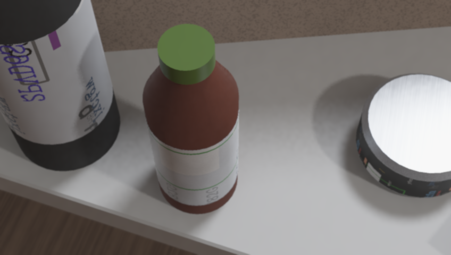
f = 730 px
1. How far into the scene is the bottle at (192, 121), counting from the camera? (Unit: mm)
402 millimetres
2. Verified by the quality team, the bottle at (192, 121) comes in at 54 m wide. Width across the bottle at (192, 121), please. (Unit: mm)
I think there's been a mix-up: it looks like 54 millimetres, not 54 m.
